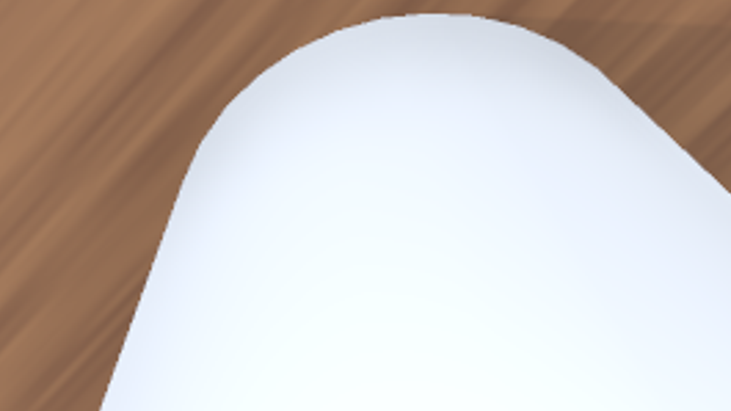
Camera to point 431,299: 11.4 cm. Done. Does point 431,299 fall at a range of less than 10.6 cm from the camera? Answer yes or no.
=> No.
